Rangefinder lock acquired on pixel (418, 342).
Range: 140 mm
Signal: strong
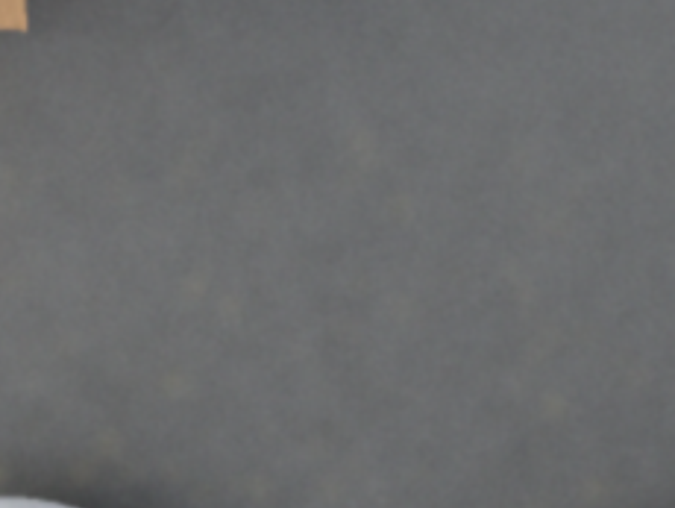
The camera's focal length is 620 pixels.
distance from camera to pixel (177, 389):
140 mm
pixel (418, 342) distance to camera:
140 mm
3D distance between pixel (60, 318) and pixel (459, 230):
90 mm
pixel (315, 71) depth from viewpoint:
125 mm
